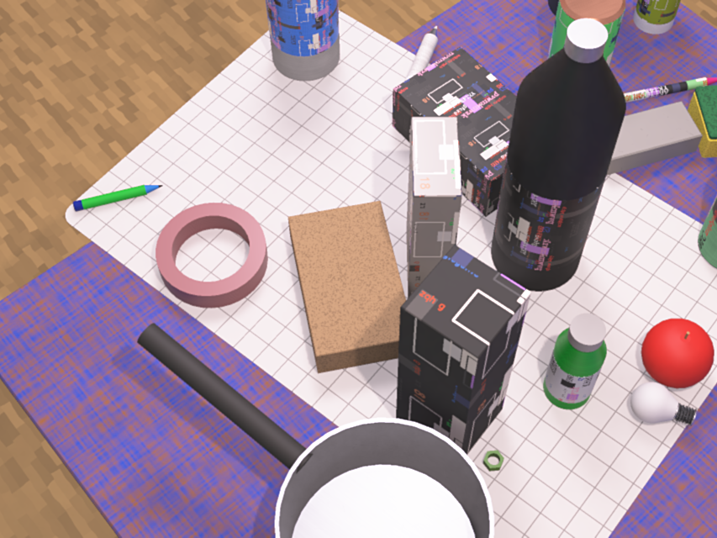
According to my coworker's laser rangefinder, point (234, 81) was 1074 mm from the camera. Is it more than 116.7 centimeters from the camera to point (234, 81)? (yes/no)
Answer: no
